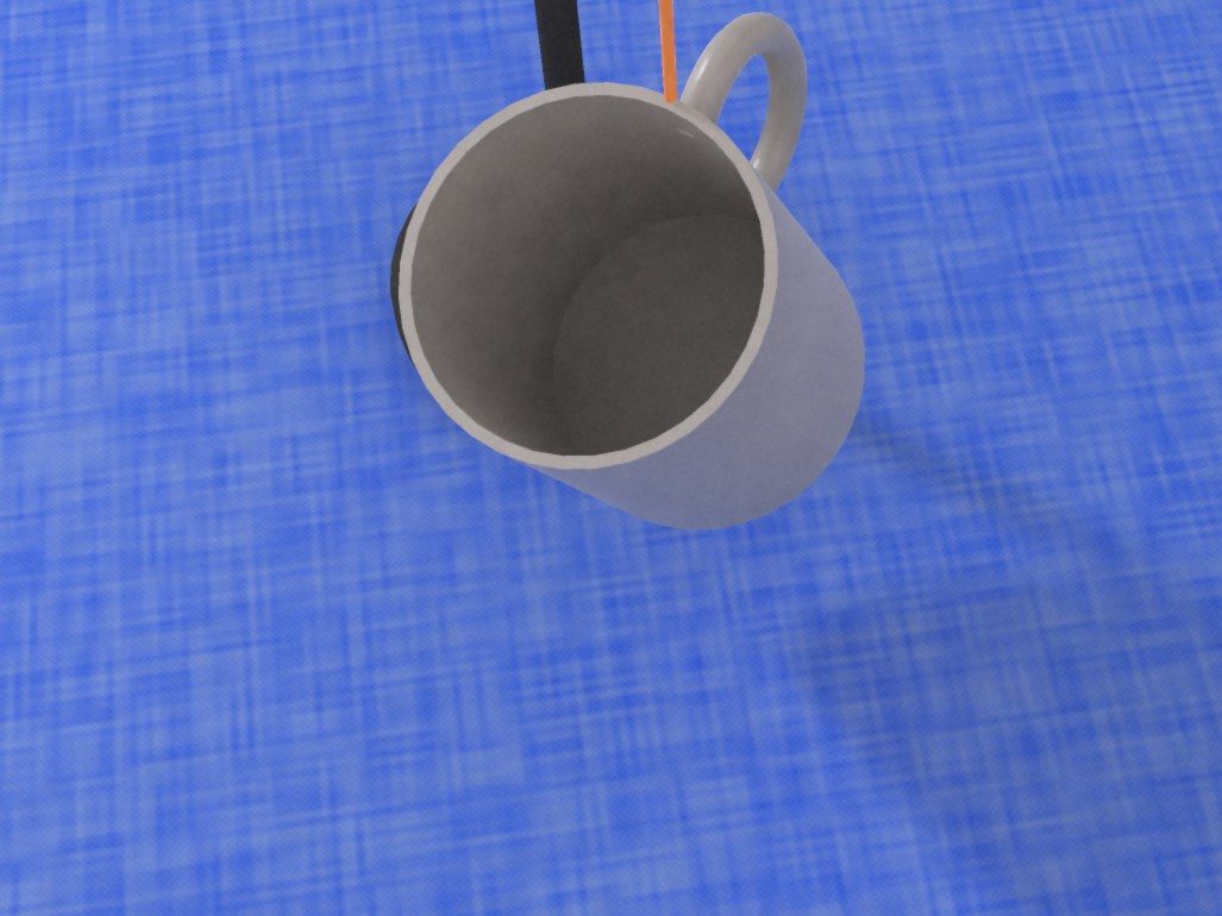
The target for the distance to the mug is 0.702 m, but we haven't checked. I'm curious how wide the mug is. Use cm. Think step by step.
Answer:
Distance ≈ 54.0 cm
Edge pixels: (406, 339), (822, 252)
Size in the image = √((822 - 406)² + (339 - 252)²) = 425 px
Focal length ≈ 2260 px
Physical size = distance · size in the image / focal length = 54.0 · 425 / 2260 = 10.2 cm
